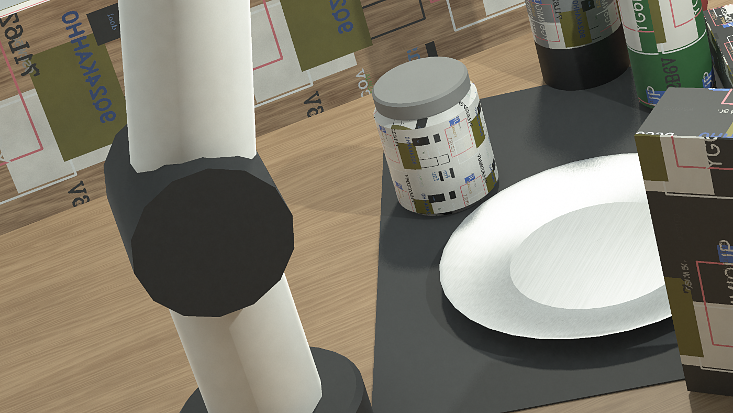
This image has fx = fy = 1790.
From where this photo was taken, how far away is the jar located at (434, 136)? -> 1.35 m
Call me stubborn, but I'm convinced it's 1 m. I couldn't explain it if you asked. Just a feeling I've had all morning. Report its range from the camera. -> 1.35 m
